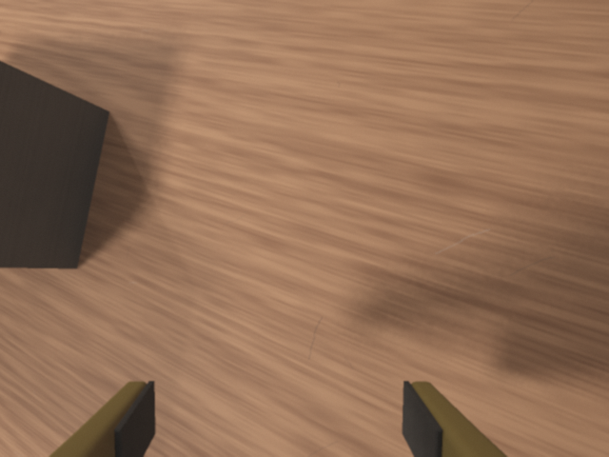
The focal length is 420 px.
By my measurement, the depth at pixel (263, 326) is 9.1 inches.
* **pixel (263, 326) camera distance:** 9.1 inches
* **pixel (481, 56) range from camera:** 8.1 inches
